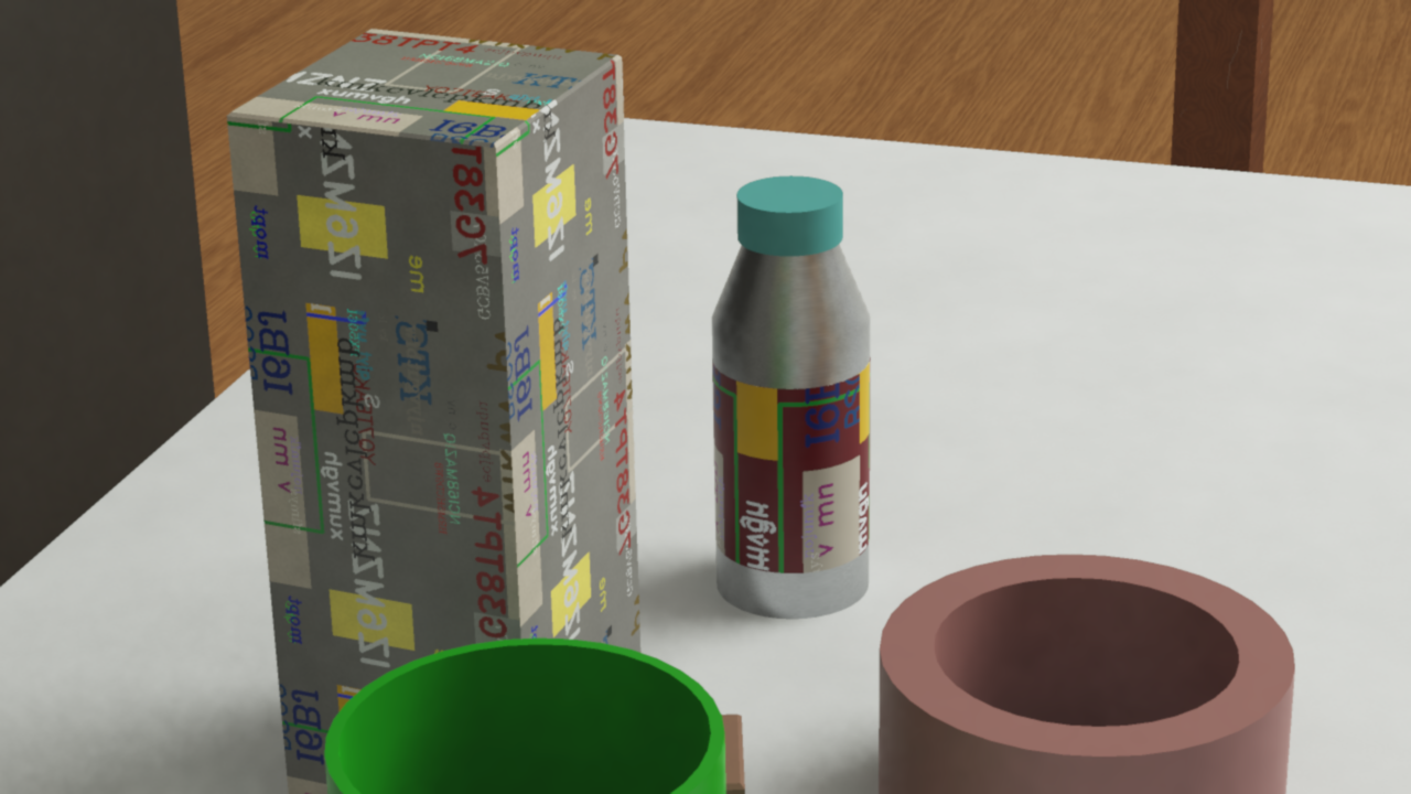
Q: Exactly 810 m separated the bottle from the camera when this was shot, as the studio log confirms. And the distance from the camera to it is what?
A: That 810 m doesn't fit this picture. I'd estimate 813 millimeters.
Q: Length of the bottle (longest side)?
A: Roughly 129 millimeters.
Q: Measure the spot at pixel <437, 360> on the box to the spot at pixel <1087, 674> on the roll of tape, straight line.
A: Roughly 206 millimeters.
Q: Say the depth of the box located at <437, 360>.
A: Roughly 679 millimeters.
